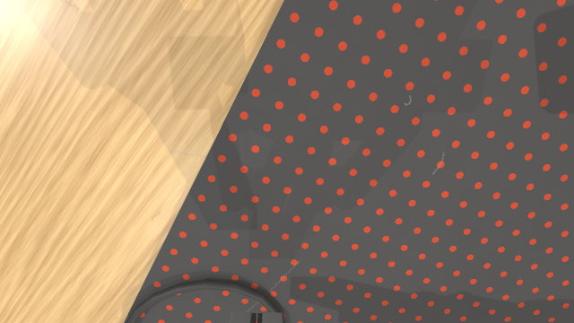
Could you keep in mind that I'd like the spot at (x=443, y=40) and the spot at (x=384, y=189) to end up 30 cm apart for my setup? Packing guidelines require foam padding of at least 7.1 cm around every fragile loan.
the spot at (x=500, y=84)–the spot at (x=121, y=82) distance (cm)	13.9
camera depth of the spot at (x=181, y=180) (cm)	14.2
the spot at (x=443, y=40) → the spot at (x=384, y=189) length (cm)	5.9
